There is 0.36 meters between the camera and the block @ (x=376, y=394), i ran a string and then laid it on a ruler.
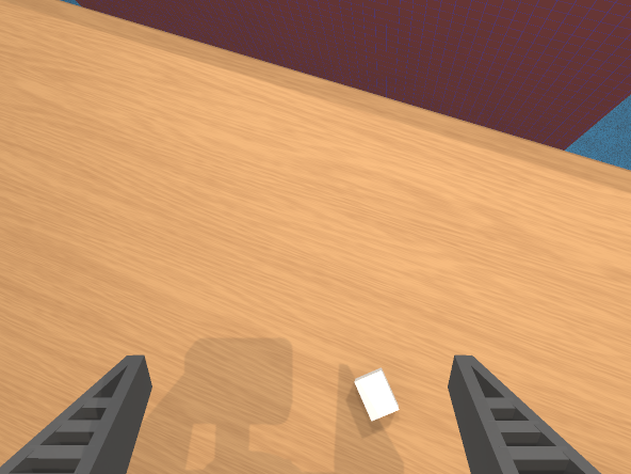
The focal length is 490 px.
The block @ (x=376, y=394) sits 0.36 meters from the camera.
